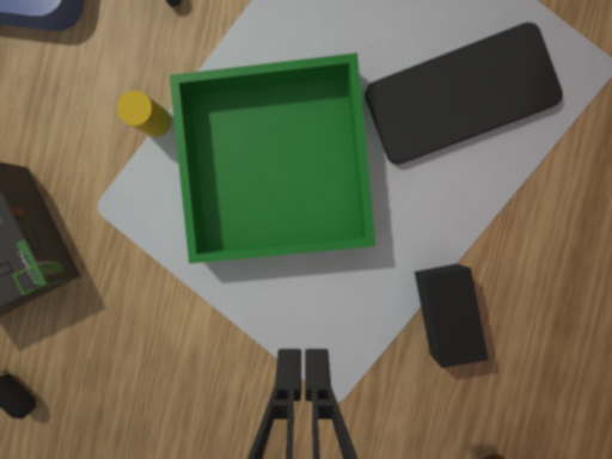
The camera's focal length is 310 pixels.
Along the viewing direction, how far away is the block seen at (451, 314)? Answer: approximately 259 millimetres
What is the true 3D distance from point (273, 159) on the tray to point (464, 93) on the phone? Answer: approximately 179 millimetres
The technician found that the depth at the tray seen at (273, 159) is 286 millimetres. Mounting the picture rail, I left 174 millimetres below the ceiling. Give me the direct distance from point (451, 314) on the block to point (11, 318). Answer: approximately 410 millimetres
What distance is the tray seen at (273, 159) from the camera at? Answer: 286 millimetres
